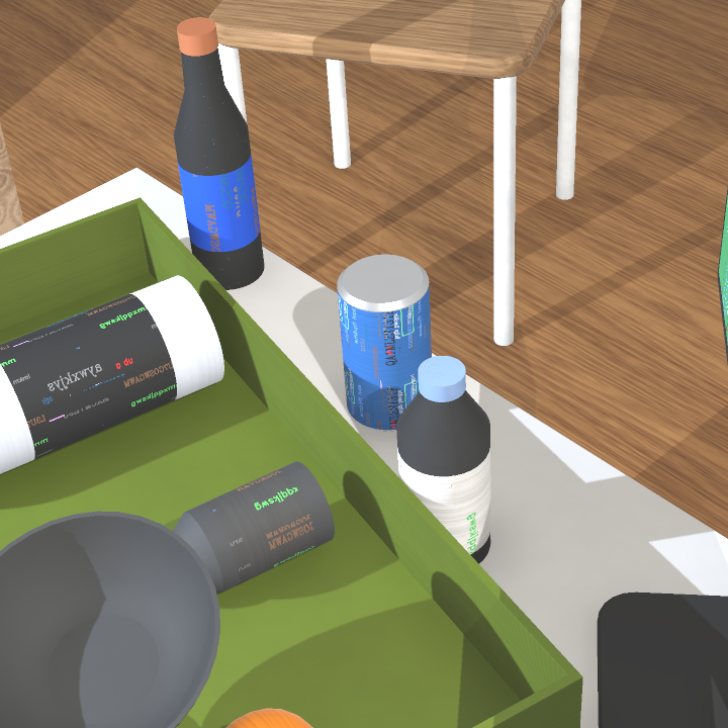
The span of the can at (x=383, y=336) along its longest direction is 0.133 m.
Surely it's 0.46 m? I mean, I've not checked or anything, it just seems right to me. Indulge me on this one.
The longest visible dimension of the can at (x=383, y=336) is 0.133 m.
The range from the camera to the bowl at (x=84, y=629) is 0.928 m.
